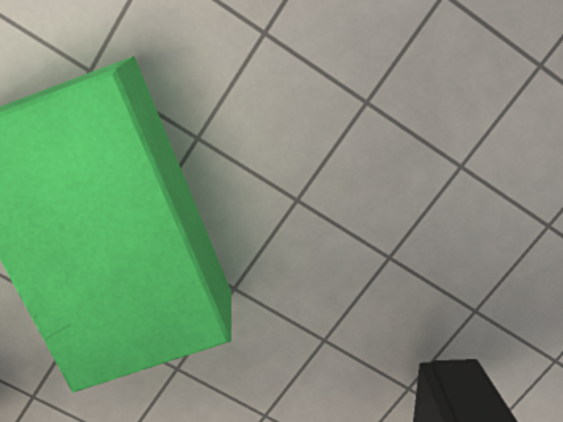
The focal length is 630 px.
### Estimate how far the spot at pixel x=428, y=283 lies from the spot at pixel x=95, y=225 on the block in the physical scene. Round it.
The spot at pixel x=95, y=225 on the block and the spot at pixel x=428, y=283 are 6 cm apart.

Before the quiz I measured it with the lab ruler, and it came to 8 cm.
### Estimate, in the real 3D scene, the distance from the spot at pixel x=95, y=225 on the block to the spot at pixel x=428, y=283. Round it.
The distance from the spot at pixel x=95, y=225 on the block to the spot at pixel x=428, y=283 is 8 cm.

